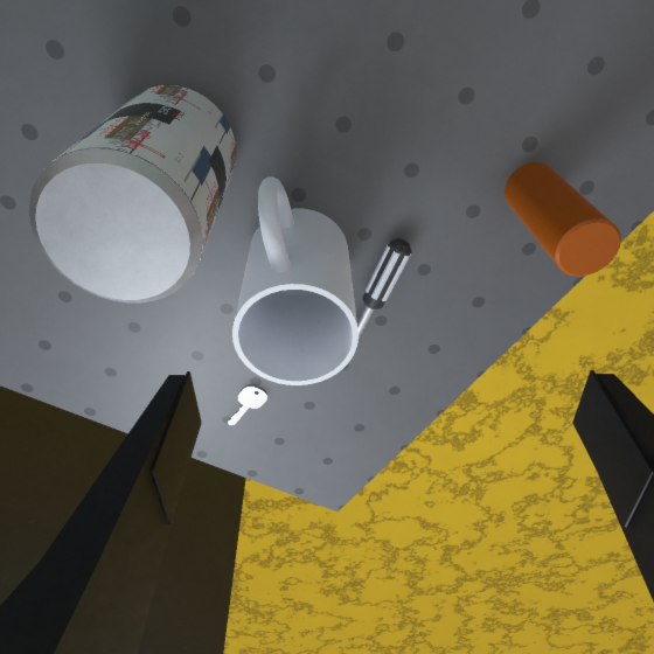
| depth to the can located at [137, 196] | 19.4 centimeters. |
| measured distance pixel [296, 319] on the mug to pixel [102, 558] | 25.9 centimeters. |
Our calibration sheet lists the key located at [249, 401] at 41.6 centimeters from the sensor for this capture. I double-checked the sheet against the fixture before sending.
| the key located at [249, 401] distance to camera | 41.6 centimeters. |
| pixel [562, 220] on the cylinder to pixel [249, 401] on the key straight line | 26.4 centimeters. |
